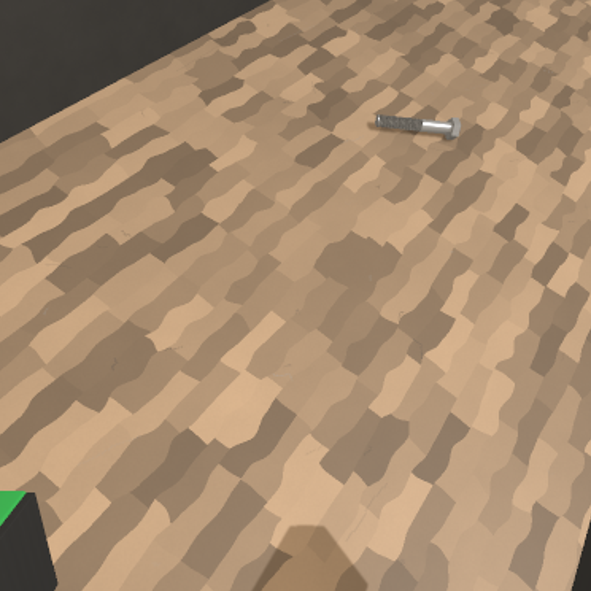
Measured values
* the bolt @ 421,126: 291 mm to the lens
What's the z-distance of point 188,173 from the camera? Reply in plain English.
In camera coordinates, point 188,173 has a depth of 250 mm.

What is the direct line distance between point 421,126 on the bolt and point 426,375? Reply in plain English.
A straight line from point 421,126 on the bolt to point 426,375 would be 151 mm long.

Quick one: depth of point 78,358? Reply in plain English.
Relative to the camera, point 78,358 sits at a depth of 190 mm.

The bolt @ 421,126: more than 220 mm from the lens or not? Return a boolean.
True

